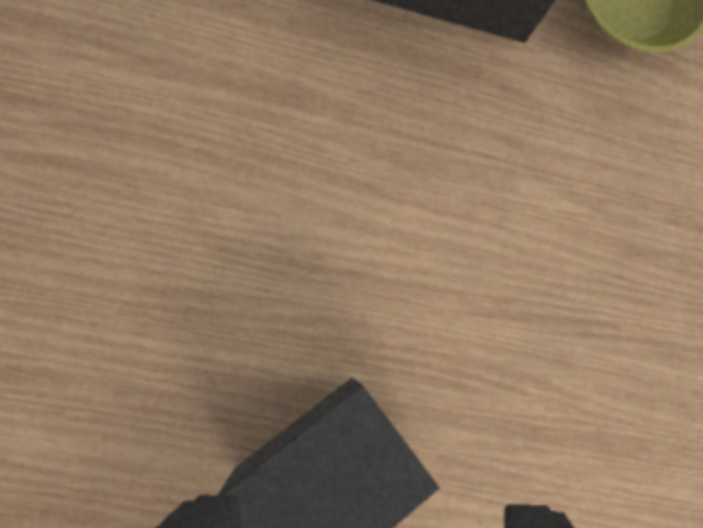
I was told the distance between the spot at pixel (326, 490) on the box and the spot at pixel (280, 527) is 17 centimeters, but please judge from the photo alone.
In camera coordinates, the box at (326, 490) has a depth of 18.2 centimeters.
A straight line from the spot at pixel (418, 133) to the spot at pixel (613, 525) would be 21.2 centimeters long.
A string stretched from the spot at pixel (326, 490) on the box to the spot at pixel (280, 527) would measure 2 centimeters.
